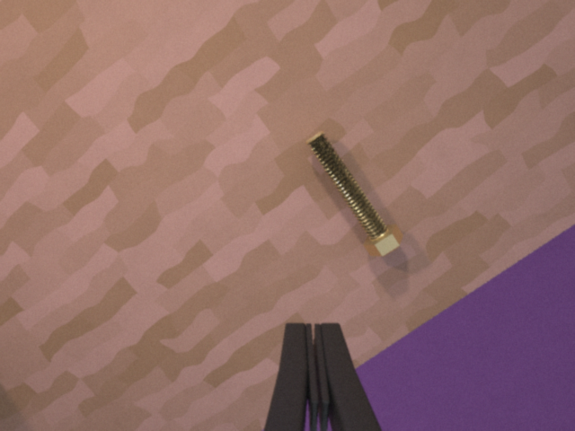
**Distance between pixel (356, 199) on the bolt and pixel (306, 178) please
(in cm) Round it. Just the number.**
5

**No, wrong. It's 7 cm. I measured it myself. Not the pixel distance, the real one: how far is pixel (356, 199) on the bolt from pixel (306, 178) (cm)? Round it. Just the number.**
7

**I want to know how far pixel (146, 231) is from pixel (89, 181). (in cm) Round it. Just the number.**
10

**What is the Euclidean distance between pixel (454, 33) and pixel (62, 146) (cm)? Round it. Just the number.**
50

